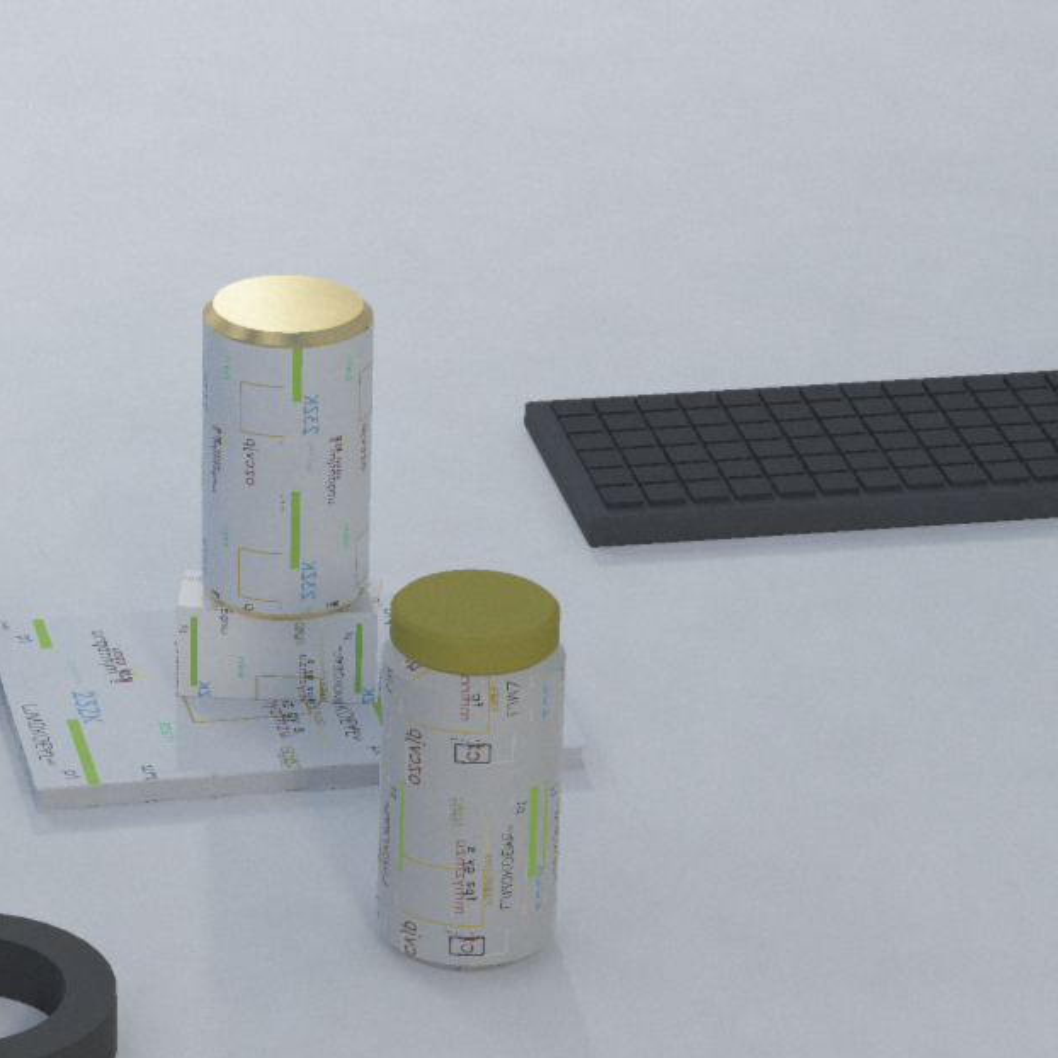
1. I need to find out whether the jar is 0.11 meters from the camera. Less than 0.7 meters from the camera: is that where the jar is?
No.
